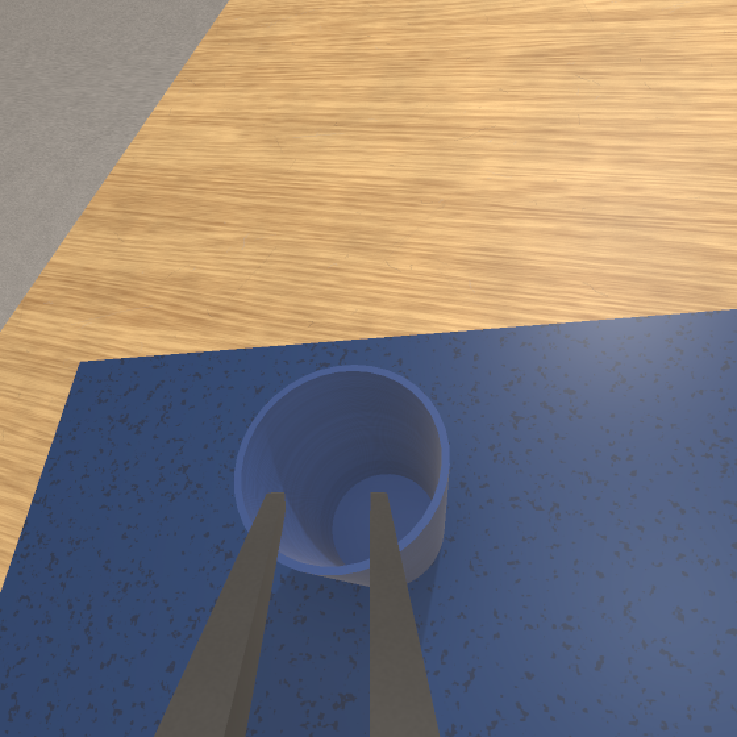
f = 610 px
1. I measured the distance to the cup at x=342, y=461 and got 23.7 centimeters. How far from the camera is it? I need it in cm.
23.7 centimetres
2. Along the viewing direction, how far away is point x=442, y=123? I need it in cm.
35.9 centimetres
